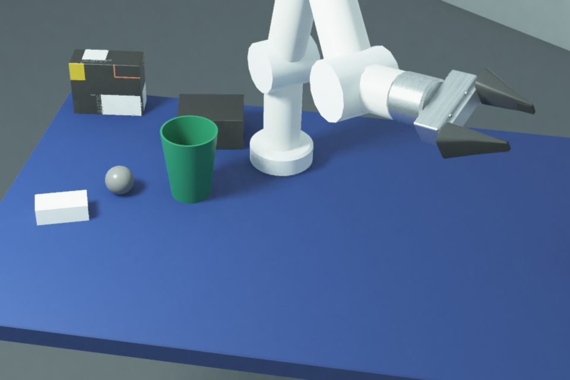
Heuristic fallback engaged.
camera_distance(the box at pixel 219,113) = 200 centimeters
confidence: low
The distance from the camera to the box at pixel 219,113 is 164 centimeters.
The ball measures 4 centimeters across.
